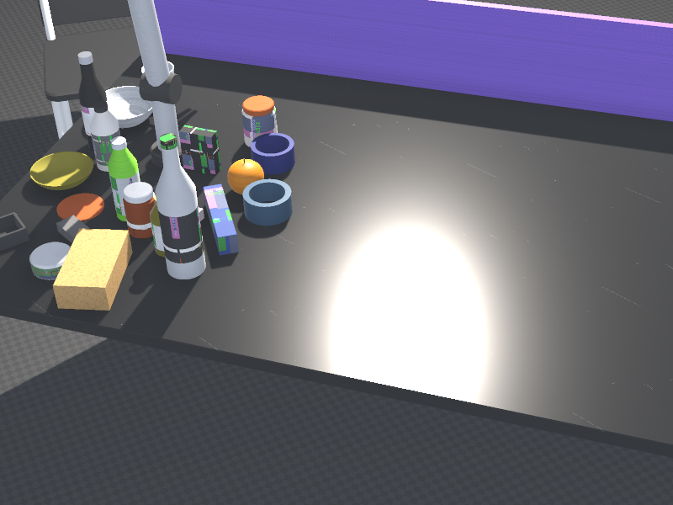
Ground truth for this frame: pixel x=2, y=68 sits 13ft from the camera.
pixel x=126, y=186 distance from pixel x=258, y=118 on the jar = 1ft
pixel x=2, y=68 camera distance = 13ft
